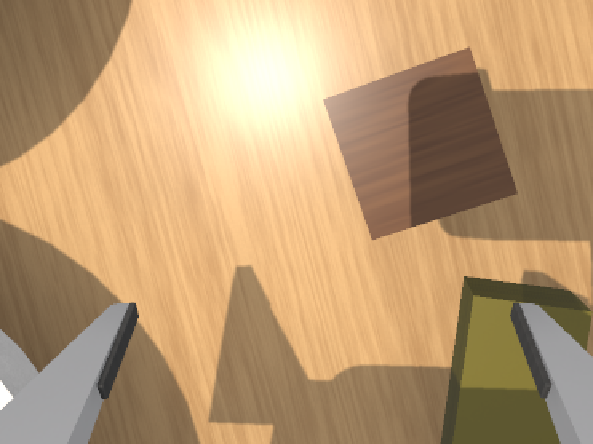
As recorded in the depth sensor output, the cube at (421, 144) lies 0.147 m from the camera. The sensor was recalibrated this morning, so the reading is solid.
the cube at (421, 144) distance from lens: 0.147 m
